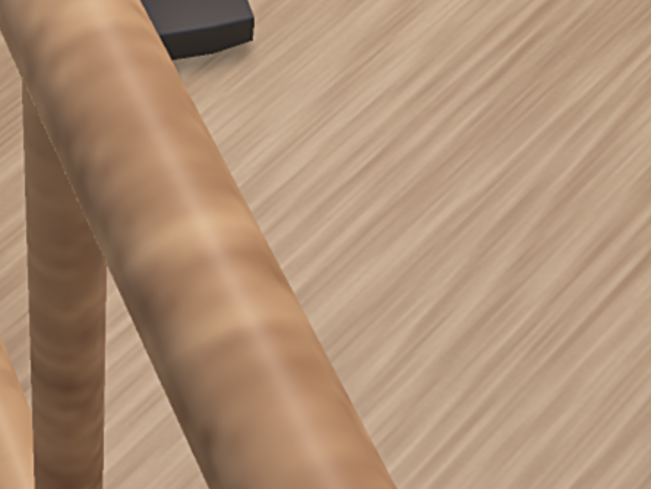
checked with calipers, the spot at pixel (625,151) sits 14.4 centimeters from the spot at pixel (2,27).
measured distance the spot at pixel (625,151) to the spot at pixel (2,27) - 14.4 centimeters.
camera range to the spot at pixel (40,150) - 14.4 centimeters.
